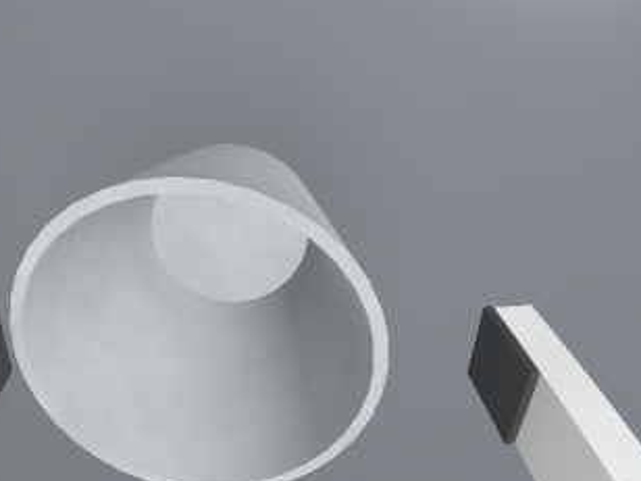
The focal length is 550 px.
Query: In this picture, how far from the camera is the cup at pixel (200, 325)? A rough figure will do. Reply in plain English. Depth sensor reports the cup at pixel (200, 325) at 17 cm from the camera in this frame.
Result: The cup at pixel (200, 325) has a depth from the camera of 17 cm.
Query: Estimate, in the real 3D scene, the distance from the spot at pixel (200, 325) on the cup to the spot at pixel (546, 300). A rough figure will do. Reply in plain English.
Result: The Euclidean distance from the spot at pixel (200, 325) on the cup to the spot at pixel (546, 300) measures 12 cm.
